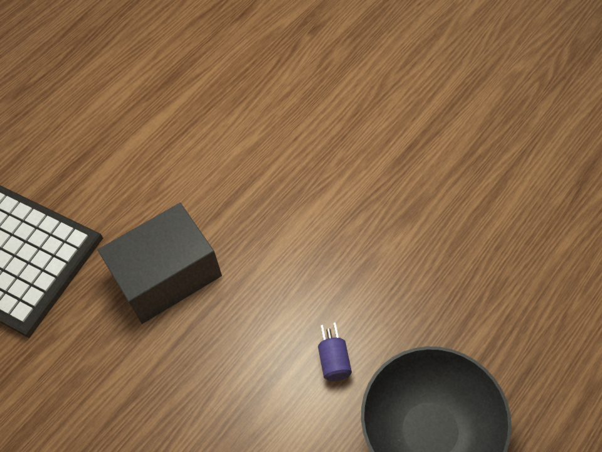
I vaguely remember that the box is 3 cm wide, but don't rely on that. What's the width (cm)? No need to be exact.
9 cm.
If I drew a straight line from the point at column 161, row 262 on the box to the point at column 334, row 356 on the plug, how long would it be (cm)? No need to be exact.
19 cm.
